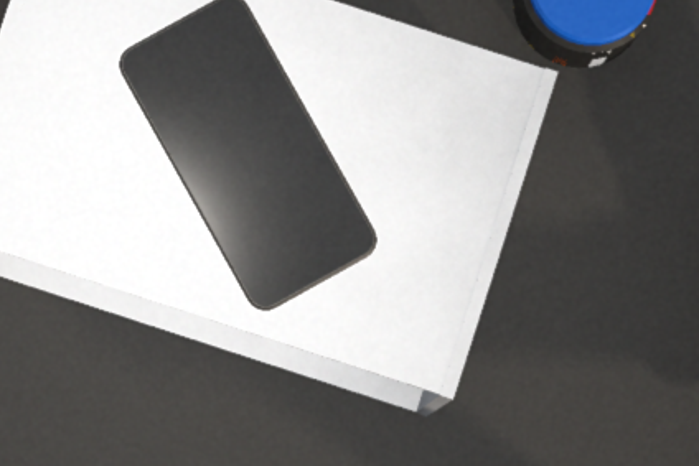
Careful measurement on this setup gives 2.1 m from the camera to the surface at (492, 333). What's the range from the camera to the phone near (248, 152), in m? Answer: It's 1.79 m away.
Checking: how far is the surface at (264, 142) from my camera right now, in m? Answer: Depth: 1.79 m.
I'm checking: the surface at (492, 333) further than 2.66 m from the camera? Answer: Nope.
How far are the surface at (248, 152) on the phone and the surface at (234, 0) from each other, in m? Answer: It comes to 0.07 m.
